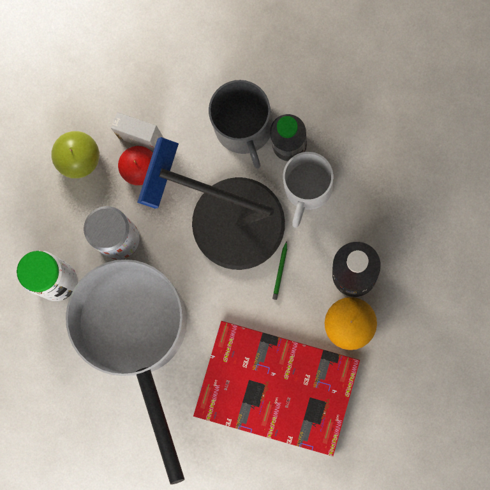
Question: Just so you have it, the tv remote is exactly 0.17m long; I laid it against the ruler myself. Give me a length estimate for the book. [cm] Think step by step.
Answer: Distance ≈ 206.5 cm
Endpoints: (207, 368), (346, 408)
Size in pixels = √((346 - 207)² + (408 - 368)²) = 145 px
Focal length ≈ 1370 px
True size = distance · size in pixels / focal length = 206.5 · 145 / 1370 = 21.9 cm
